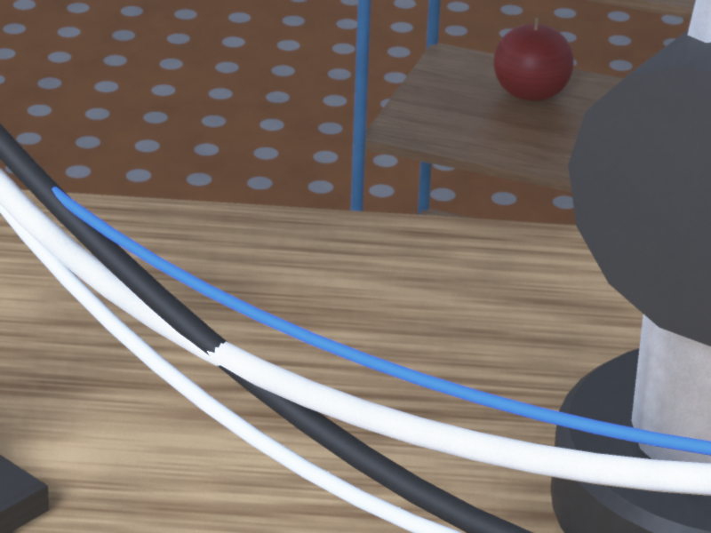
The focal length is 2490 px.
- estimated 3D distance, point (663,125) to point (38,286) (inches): 12.9
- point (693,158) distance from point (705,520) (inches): 5.2
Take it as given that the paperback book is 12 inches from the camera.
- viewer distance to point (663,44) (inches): 104.6
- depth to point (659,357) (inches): 33
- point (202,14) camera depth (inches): 105.7
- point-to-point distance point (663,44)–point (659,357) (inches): 73
